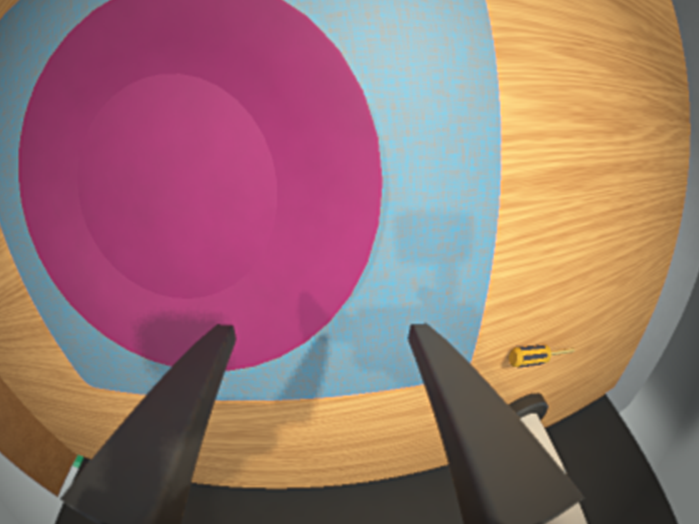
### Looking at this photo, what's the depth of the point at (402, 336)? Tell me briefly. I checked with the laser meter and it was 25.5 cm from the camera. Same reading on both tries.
25.5 cm, going by the figure you gave.

